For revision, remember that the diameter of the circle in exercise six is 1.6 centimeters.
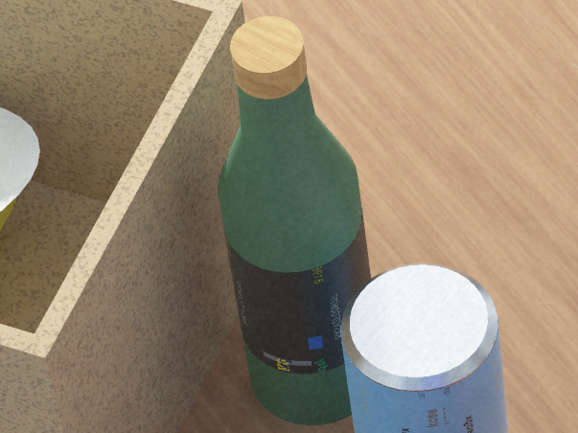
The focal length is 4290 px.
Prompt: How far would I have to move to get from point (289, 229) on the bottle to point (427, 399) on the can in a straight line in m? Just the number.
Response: 0.09

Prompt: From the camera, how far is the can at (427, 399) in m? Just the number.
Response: 1.78

